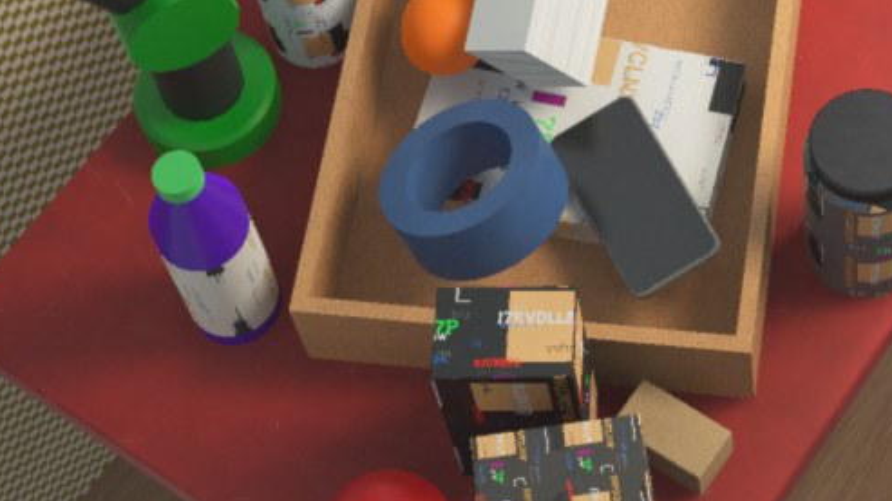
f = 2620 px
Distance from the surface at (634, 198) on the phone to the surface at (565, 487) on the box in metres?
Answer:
Somewhere around 0.28 meters.
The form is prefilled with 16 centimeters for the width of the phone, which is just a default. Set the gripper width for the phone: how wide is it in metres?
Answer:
Around 0.07 meters across.
